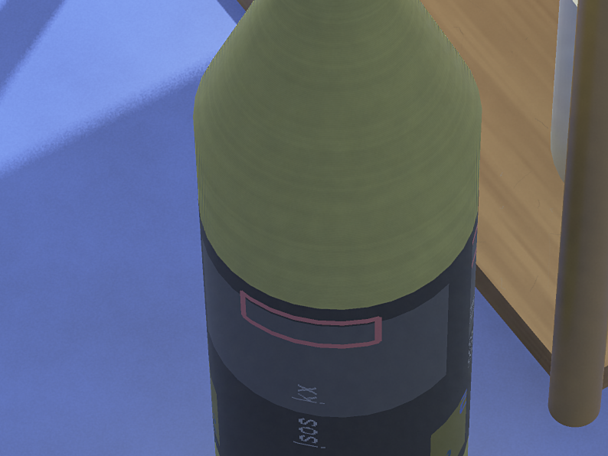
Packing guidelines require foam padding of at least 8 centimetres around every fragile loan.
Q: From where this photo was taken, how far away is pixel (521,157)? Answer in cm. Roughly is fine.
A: approx. 111 centimetres
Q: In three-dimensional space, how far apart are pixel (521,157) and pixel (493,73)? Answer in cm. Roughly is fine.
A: approx. 4 centimetres
